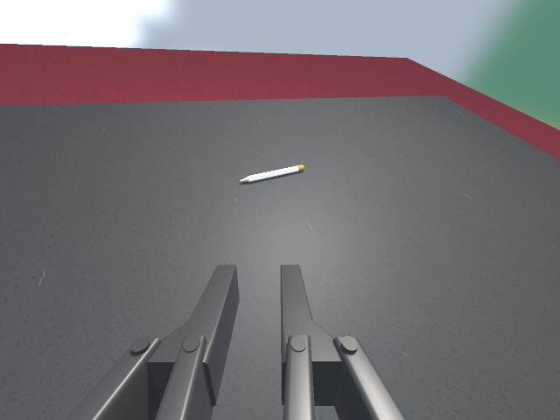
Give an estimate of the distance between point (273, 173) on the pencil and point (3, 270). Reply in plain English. Close to 32.1 centimetres.
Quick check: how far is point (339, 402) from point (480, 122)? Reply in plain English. Roughly 80.7 centimetres.
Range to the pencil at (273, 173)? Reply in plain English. 34.8 centimetres from the camera.
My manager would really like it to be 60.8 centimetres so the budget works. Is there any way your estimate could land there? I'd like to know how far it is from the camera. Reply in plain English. Looks like 34.8 centimetres.
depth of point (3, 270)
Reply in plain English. Somewhere near 21.9 centimetres.
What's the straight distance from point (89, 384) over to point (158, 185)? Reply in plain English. Looks like 23.1 centimetres.
